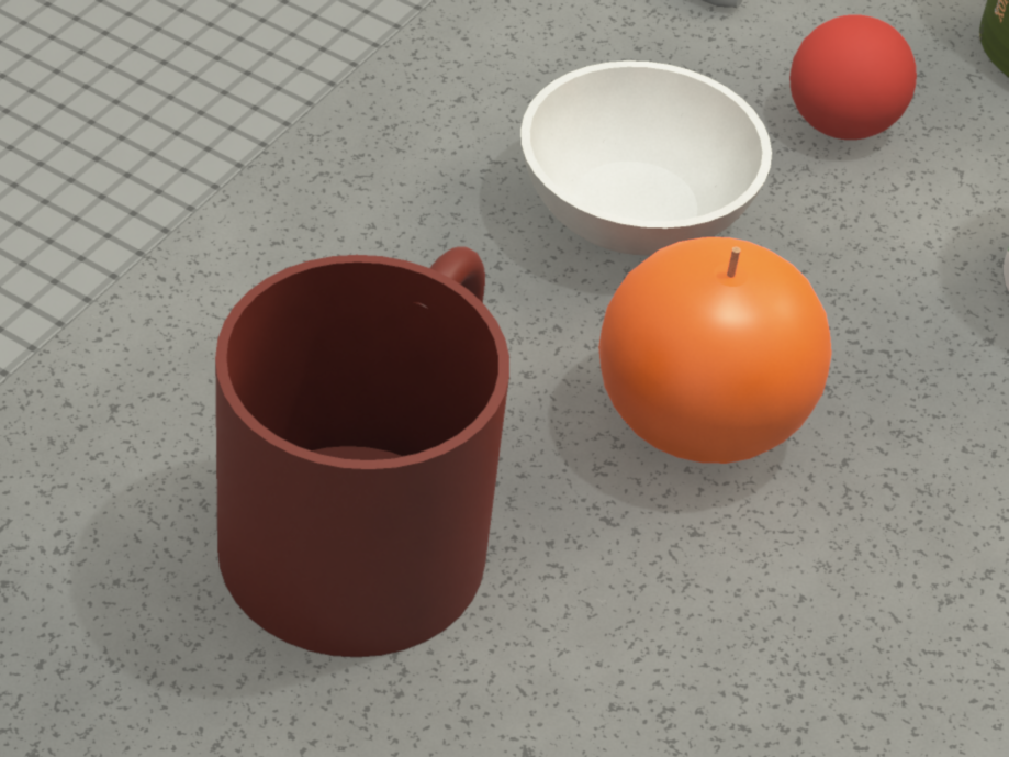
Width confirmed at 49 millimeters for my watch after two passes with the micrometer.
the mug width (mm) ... 77
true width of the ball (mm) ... 42
